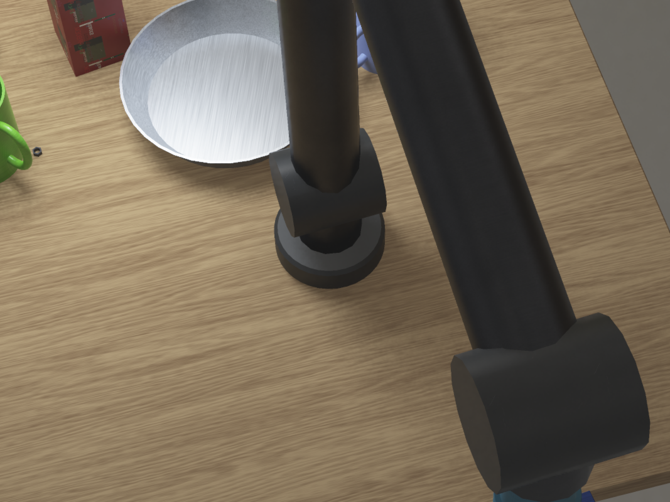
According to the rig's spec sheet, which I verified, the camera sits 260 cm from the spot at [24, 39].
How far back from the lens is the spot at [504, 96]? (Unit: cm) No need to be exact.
~252 cm

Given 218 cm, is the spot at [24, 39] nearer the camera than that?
No

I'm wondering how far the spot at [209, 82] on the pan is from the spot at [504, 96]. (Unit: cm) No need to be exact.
~45 cm

